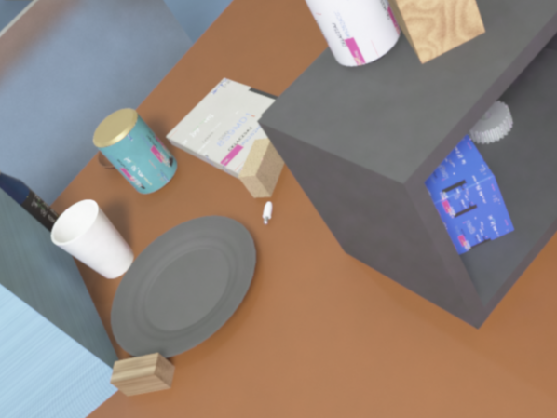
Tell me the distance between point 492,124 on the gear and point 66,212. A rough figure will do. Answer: 54 centimeters or so.
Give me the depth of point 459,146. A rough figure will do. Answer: About 63 centimeters from the camera.
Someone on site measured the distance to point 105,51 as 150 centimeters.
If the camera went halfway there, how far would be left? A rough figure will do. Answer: Going by the figure you gave, it's 75 centimeters.
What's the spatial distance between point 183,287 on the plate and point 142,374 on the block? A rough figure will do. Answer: It comes to 14 centimeters.
